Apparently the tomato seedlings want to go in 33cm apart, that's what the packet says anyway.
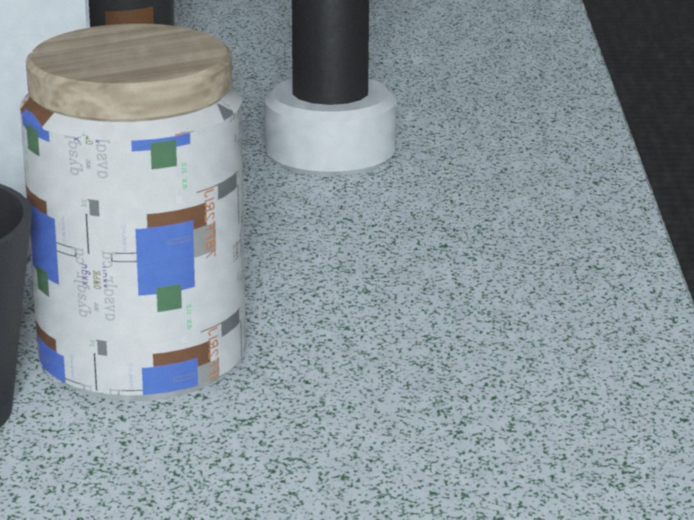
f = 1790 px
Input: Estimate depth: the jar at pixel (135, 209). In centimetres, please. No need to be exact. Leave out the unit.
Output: 66
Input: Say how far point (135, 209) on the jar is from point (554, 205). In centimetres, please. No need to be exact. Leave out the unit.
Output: 29
